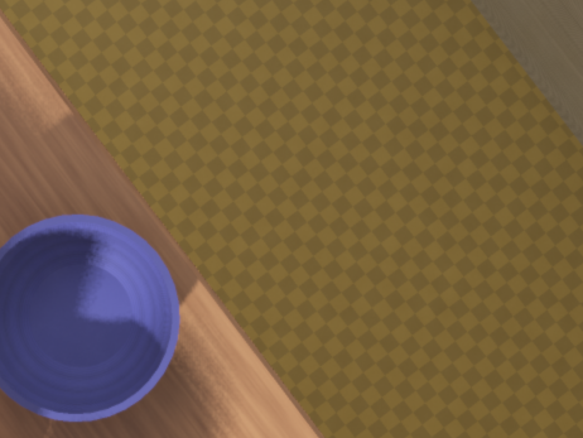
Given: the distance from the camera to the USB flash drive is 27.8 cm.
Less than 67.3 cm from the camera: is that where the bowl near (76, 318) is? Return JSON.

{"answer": false}

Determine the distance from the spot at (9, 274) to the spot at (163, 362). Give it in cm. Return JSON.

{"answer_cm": 7.4}

